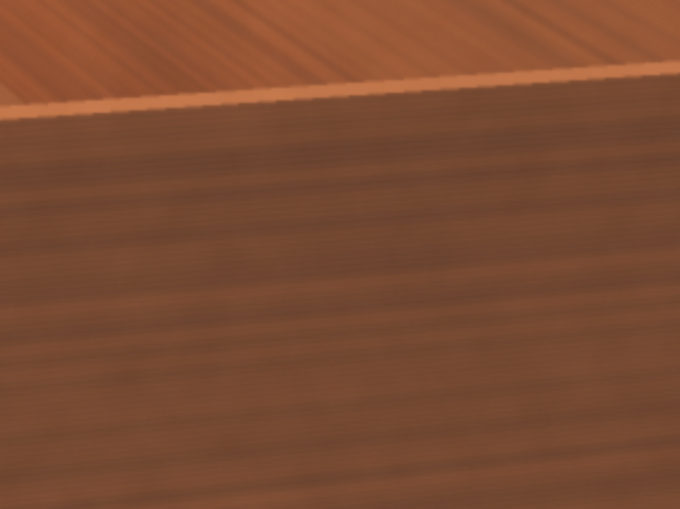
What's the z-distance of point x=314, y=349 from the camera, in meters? 0.403 m
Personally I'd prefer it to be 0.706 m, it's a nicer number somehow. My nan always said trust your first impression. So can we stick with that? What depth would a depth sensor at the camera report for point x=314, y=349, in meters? 0.403 m
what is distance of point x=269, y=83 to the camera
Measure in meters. 0.68 m
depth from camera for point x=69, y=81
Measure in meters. 0.772 m
